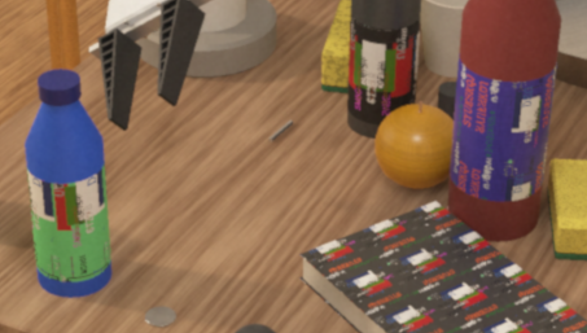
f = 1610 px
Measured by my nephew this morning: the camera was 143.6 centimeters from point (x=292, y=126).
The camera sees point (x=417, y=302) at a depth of 118.9 centimeters.
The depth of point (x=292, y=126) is 143.6 centimeters.
